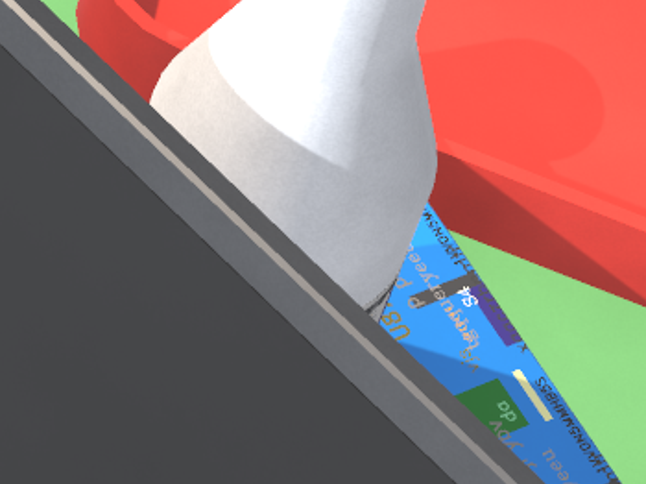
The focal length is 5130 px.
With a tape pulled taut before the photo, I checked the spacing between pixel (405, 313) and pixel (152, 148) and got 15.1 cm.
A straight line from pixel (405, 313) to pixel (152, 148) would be 15.1 cm long.
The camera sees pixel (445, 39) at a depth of 102.2 cm.
